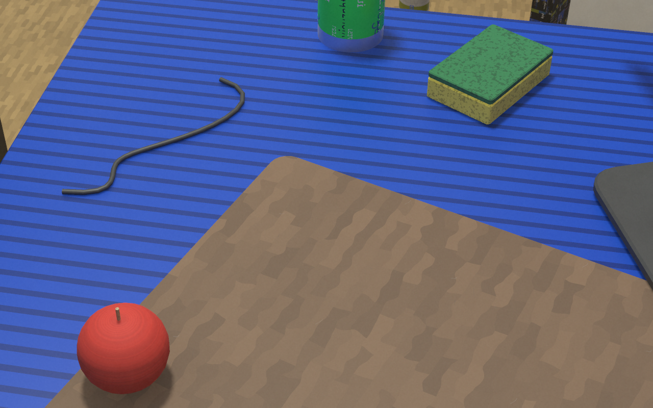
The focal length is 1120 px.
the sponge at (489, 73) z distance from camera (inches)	40.2
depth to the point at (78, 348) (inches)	29.5
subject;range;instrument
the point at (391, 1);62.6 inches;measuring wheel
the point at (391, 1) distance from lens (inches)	62.6
